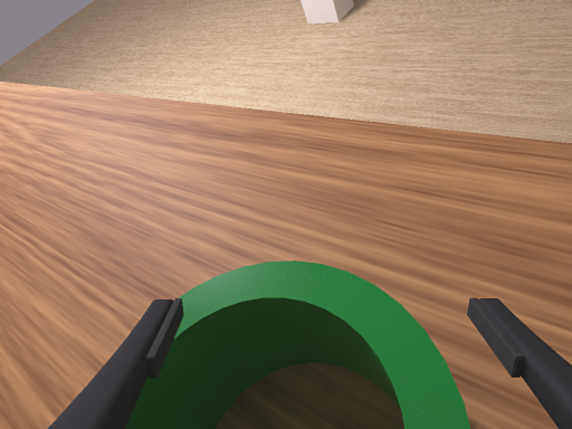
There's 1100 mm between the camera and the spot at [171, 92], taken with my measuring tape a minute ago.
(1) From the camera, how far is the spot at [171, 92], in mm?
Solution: 1100
